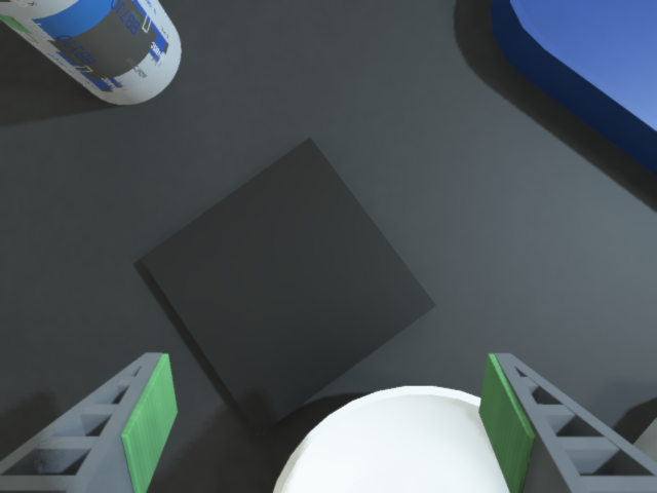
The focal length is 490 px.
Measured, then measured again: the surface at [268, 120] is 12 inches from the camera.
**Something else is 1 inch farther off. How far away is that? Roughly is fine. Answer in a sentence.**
That would be 13 inches.

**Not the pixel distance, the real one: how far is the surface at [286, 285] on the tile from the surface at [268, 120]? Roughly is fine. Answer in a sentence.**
I get 4 inches.

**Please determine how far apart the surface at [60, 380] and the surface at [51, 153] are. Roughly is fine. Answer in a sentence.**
I get 6 inches.

